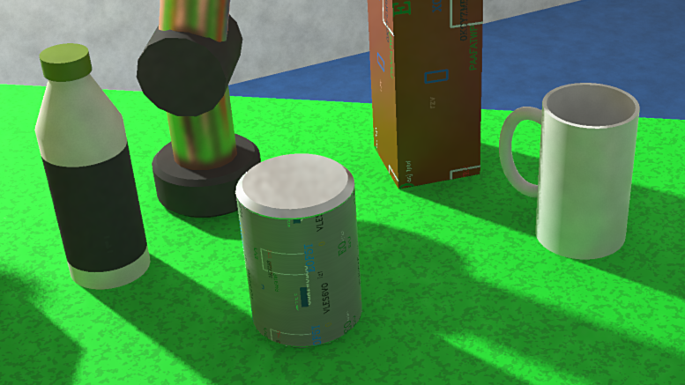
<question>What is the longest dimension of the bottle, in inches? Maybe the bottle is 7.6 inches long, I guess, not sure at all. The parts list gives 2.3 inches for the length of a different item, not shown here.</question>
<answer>About 6.9 inches</answer>
